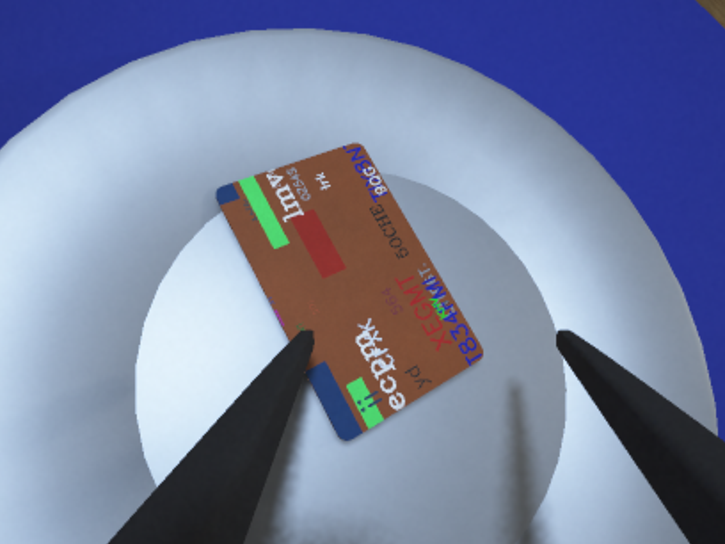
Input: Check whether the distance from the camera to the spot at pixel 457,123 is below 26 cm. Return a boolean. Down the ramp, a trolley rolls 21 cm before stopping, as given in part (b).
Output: True.
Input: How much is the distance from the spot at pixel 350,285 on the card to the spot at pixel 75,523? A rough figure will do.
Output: Around 9 cm.
